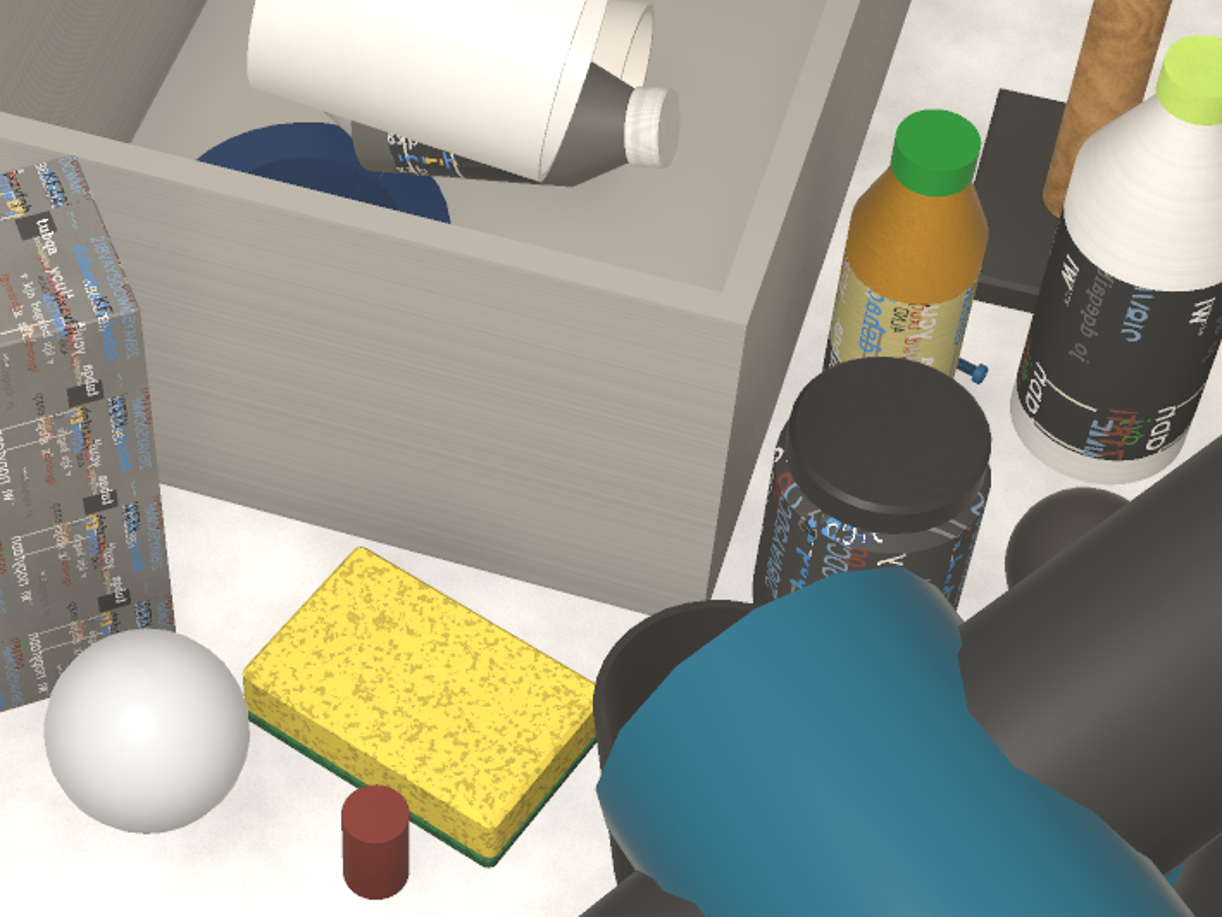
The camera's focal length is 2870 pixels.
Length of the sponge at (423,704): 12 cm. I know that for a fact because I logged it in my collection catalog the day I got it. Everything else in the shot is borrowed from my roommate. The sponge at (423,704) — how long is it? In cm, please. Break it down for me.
True size = 12.0 cm (your figure)
So the length is 12.0 cm.
